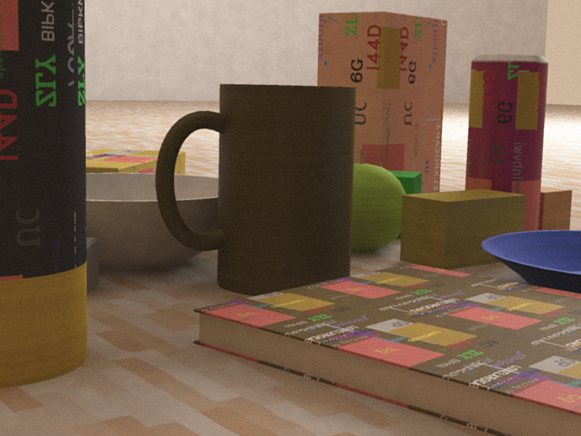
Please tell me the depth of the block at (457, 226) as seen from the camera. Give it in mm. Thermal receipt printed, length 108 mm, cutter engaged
587 mm.
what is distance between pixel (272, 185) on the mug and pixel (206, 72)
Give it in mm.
4198 mm.
